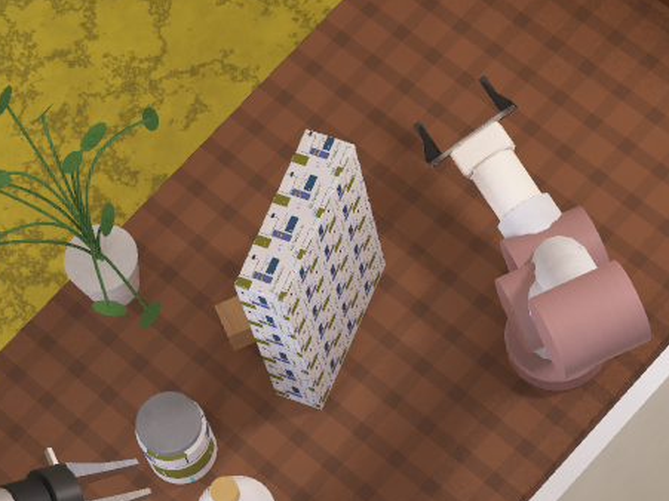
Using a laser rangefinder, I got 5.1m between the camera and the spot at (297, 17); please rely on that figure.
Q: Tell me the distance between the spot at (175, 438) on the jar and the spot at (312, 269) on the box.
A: 0.3m
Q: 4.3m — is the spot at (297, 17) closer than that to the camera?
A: No
